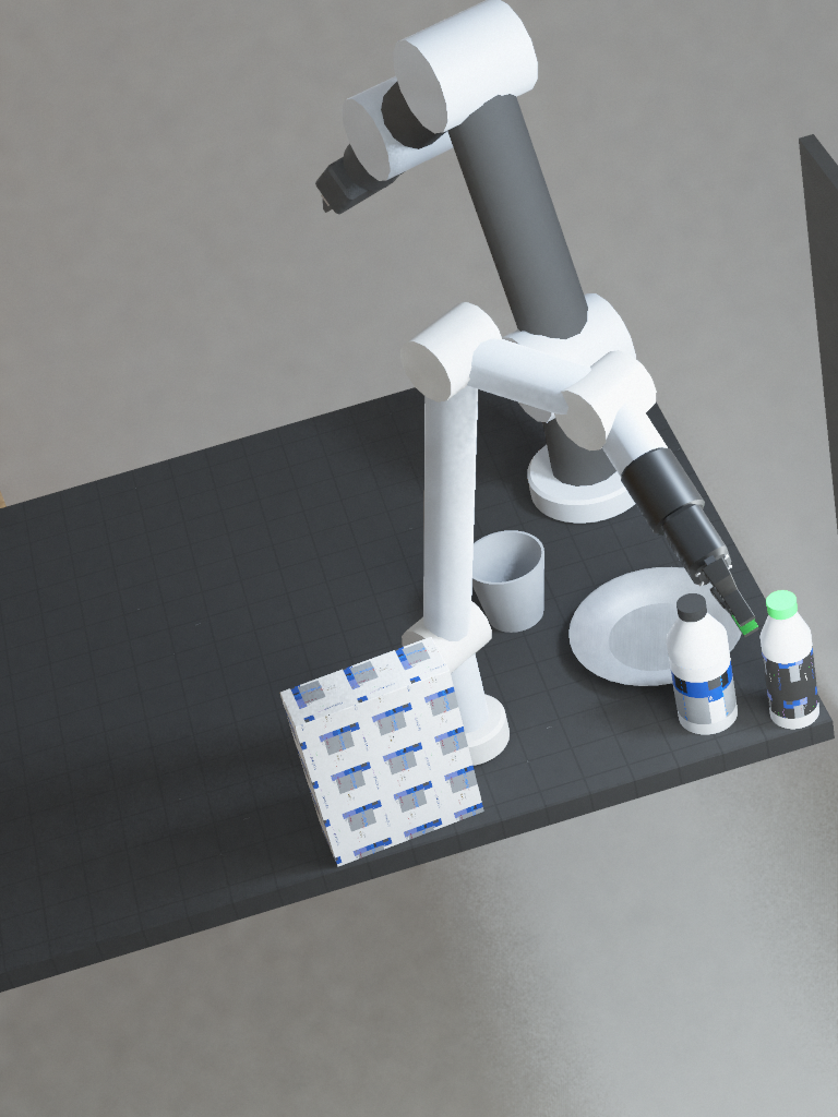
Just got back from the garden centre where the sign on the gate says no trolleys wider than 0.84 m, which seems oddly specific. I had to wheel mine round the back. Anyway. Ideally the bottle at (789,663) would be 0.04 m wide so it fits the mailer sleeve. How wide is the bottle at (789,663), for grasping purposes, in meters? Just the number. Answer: 0.05
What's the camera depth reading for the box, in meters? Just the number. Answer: 2.39
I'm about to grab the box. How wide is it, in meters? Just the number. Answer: 0.16
